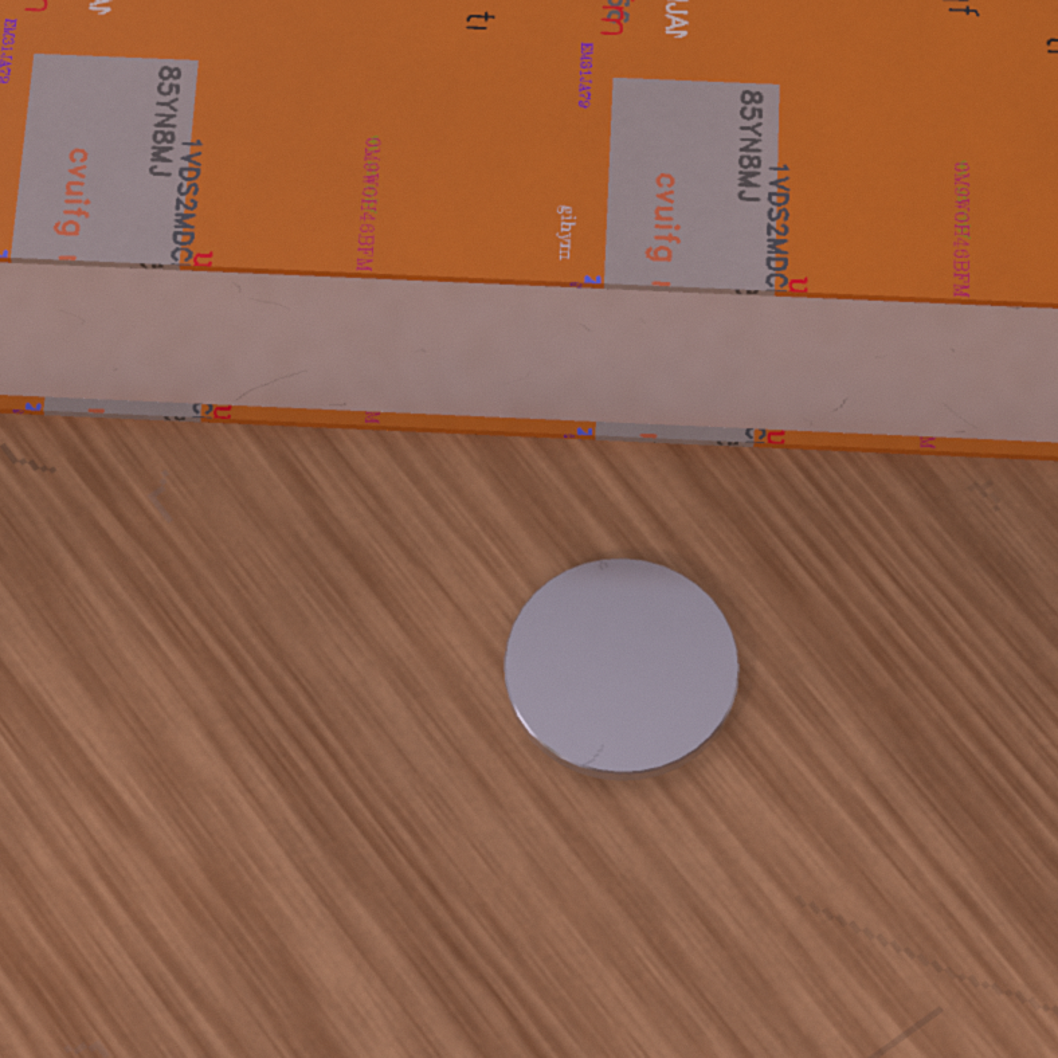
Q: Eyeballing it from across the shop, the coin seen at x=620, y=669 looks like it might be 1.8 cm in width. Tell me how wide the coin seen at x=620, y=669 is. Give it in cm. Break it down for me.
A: Distance from the camera ~ 37.8 cm
Edge pixels: (504, 669), (739, 669)
Apparent size = 739 - 504 = 235 px
Focal length ~ 4050 px
True size = distance from the camera * apparent size / focal length = 37.8 * 235 / 4050 = 2.2 cm
